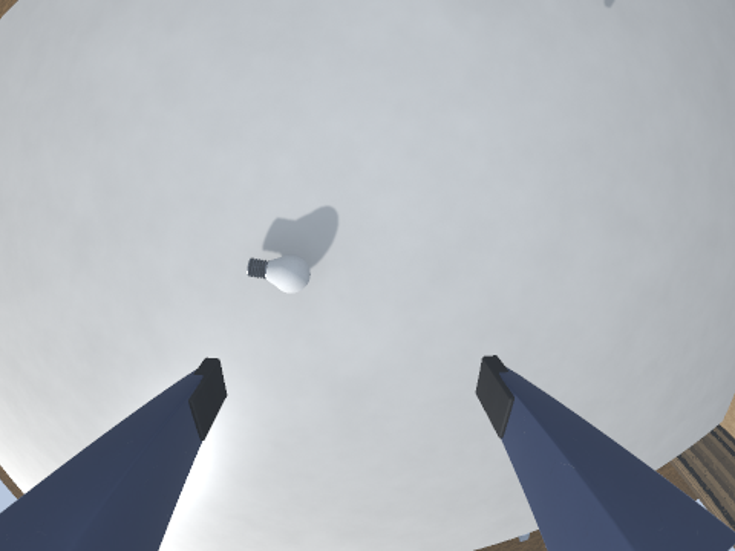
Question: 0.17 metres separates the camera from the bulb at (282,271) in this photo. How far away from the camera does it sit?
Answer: 0.17 metres

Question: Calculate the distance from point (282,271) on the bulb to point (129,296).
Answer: 0.12 metres

